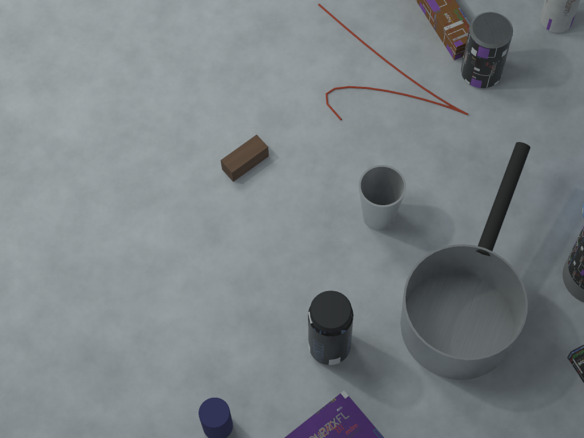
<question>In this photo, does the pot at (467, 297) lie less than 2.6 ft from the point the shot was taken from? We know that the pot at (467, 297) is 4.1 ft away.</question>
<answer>No</answer>
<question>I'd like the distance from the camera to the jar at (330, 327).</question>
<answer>Around 3.7 ft</answer>
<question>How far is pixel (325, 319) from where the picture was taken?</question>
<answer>Around 3.7 ft</answer>
